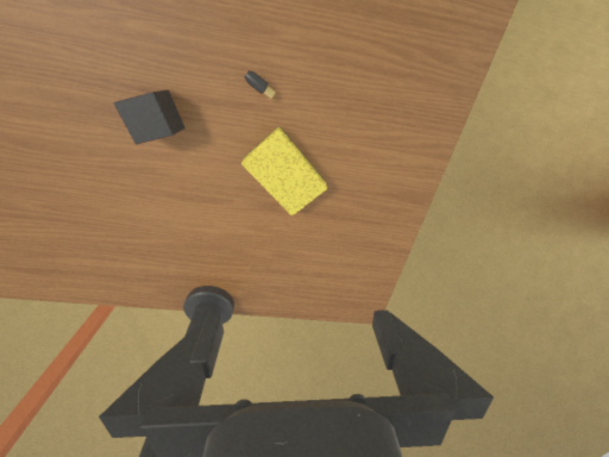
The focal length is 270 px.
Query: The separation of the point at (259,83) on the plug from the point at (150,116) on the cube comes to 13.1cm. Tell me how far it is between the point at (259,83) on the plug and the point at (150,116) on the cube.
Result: From the point at (259,83) on the plug to the point at (150,116) on the cube it is 13.1cm.
